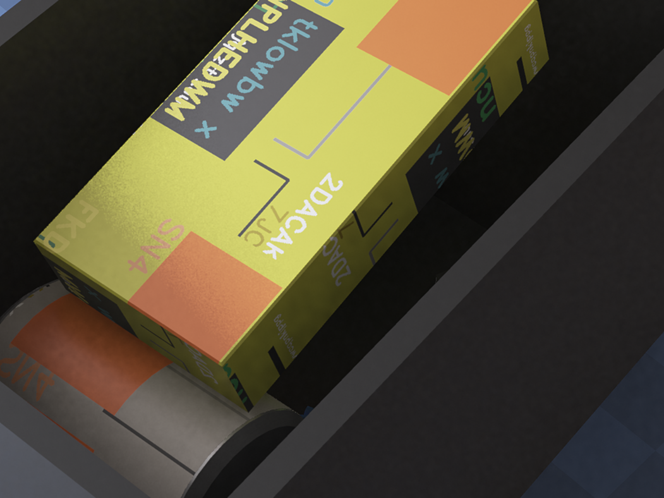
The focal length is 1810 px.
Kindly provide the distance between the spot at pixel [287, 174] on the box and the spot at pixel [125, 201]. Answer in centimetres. Roughly 5.8 centimetres
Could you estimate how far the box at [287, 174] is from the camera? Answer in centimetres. Roughly 62.1 centimetres
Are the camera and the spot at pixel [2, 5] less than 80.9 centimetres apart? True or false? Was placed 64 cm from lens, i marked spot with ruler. True
